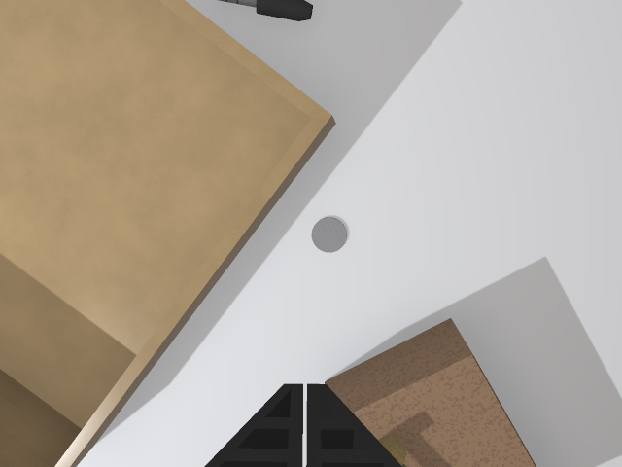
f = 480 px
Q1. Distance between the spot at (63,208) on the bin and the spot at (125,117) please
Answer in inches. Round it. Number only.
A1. 3

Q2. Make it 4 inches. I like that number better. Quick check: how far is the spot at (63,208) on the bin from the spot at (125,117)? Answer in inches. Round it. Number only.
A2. 3

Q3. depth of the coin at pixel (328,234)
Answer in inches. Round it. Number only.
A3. 13

